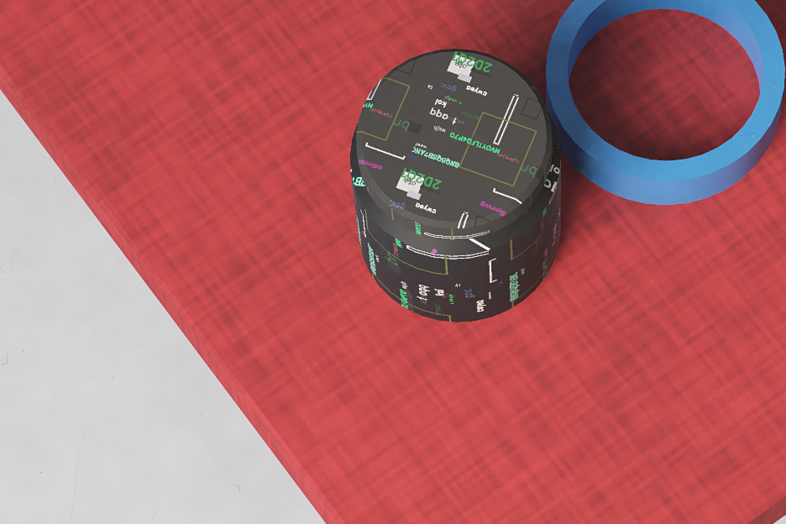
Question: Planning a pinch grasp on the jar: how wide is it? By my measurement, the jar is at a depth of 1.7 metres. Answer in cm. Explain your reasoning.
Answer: Depth ≈ 170.0 cm (given)
Endpoints: (353, 185), (560, 185)
Span in pixels = 560 − 353 = 207 px
Focal length ≈ 3980 px
Actual span = depth × span in pixels / focal length = 170.0 × 207 / 3980 = 8.8 cm
